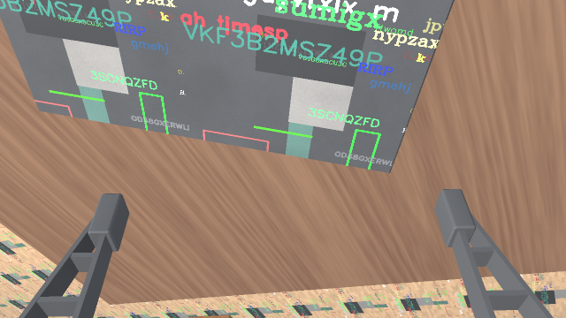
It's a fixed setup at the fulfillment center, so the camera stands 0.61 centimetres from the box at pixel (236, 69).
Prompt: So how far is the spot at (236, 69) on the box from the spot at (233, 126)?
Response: 3.8 centimetres

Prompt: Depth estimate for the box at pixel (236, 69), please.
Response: About 21.9 centimetres, going by the photo. Is 0.61 centimetres a typo?

